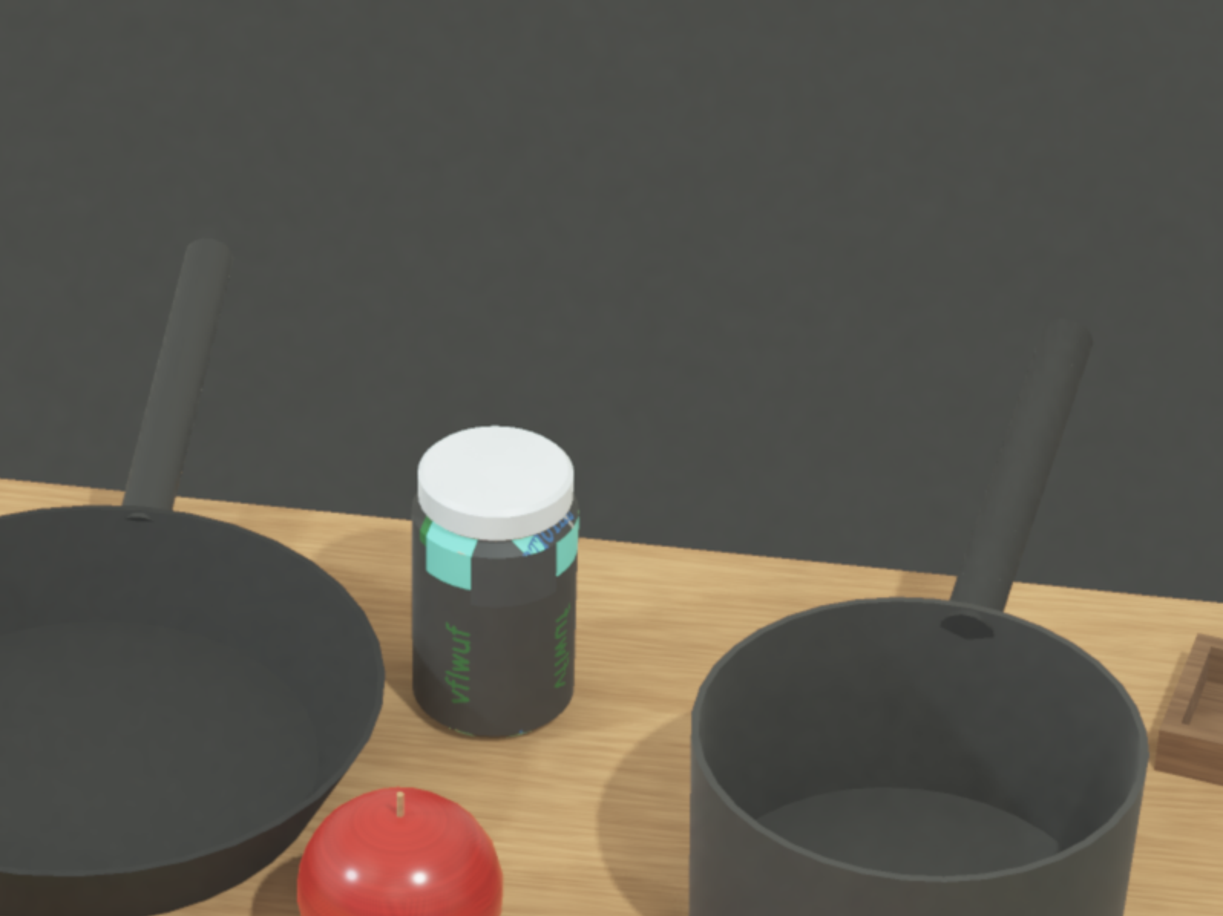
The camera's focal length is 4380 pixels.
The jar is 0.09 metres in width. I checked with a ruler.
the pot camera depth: 2.41 metres
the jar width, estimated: 0.09 metres
